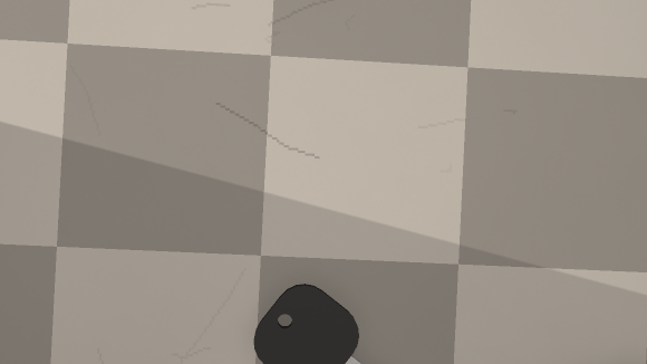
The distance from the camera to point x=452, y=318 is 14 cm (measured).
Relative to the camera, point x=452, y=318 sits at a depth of 14 cm.
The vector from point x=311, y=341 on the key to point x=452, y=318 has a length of 4 cm.
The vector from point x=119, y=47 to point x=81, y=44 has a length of 1 cm.
